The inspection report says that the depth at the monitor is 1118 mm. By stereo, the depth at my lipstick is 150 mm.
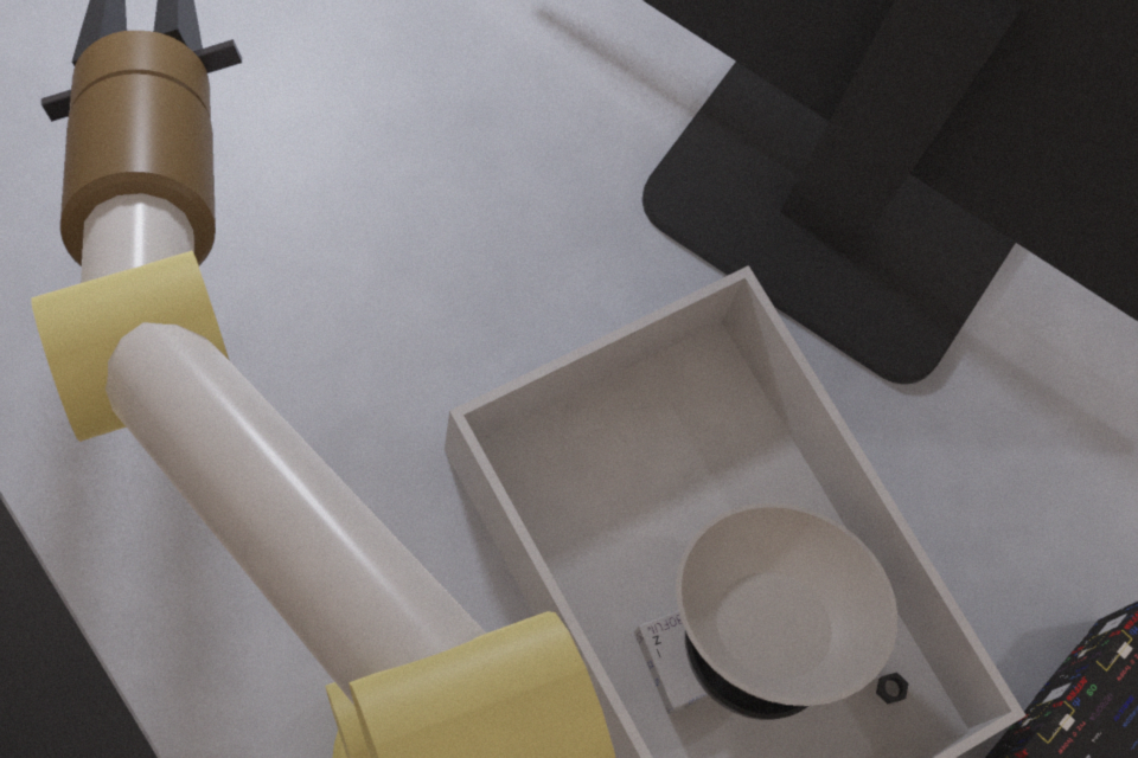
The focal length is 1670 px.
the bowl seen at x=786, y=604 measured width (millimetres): 145
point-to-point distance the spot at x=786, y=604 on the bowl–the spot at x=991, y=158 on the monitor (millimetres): 329
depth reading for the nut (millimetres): 1164
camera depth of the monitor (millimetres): 1118
